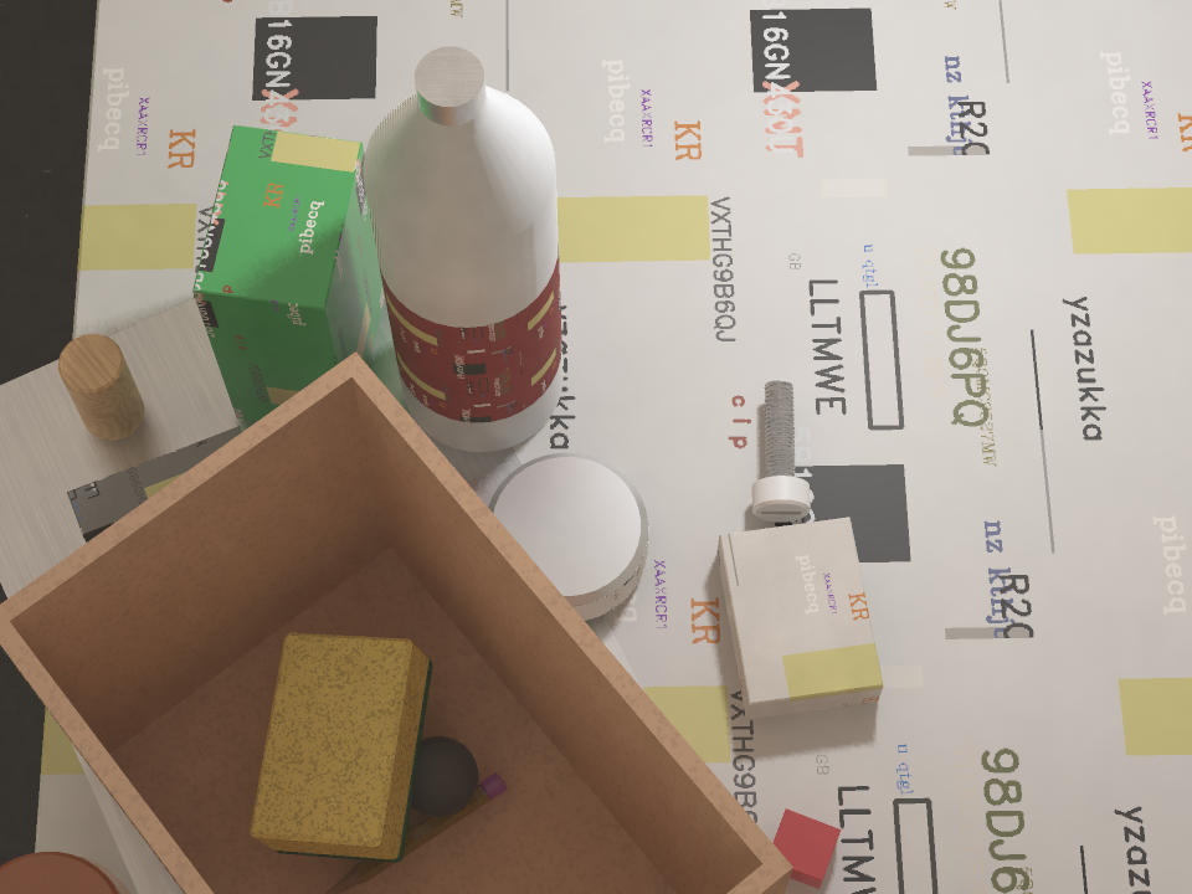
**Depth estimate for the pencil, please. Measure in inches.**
47.7 inches

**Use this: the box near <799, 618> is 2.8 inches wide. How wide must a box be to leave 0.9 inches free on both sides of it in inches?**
4.6 inches

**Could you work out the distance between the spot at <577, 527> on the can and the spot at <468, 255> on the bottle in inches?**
8.2 inches

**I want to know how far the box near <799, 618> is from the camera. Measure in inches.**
48.5 inches

